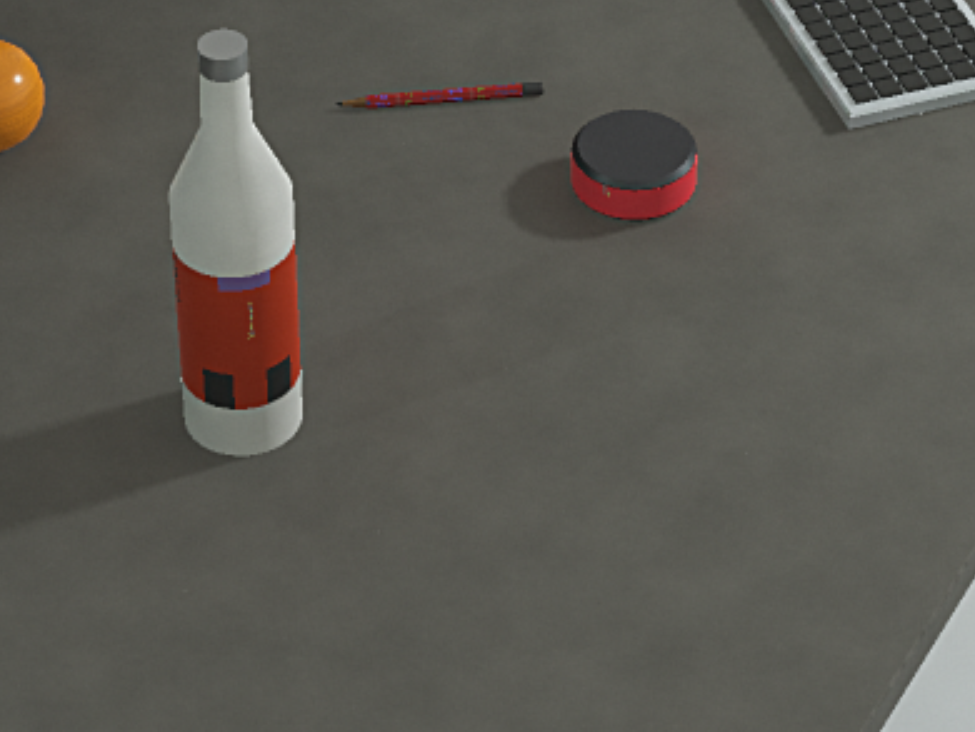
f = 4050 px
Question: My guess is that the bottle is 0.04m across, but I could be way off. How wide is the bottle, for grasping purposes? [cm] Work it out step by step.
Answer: Distance from the camera ≈ 247.6 cm
Opposite edges: (174, 245), (294, 239)
Size in the image = √((294 - 174)² + (245 - 239)²) = 120 px
True size = distance from the camera × size in the image / focal length = 247.6 × 120 / 4050 = 7.3 cm
